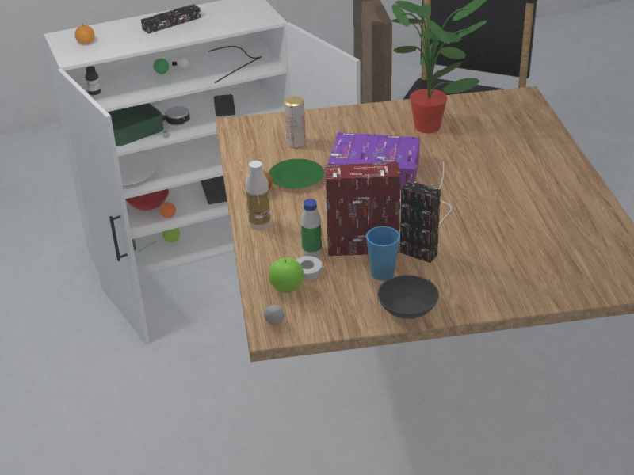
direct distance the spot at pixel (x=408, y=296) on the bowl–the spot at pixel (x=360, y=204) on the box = 23 cm
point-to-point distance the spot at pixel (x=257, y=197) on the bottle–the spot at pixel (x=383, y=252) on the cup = 35 cm
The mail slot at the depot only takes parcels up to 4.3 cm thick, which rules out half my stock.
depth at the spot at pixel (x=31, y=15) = 439 cm
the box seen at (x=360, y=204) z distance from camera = 225 cm
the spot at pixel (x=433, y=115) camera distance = 273 cm
